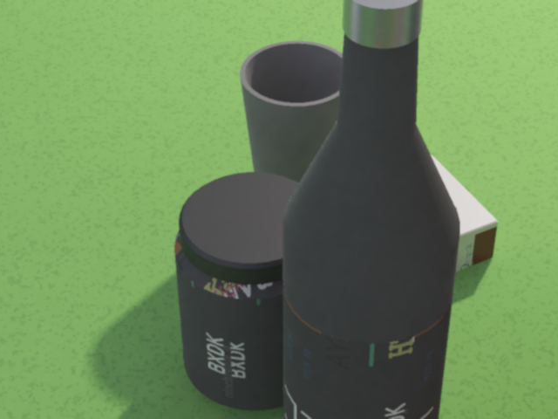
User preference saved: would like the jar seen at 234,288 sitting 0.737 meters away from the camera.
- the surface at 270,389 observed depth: 0.69 meters
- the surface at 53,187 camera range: 0.855 meters
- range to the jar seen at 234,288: 0.644 meters
